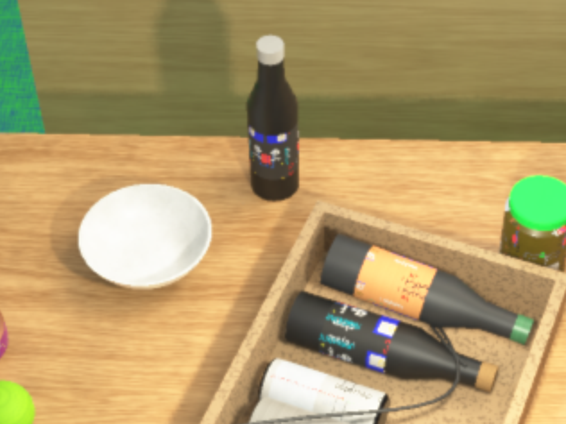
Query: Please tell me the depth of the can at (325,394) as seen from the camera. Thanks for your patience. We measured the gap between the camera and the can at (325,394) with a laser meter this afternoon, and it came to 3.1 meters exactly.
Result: 3.1 meters
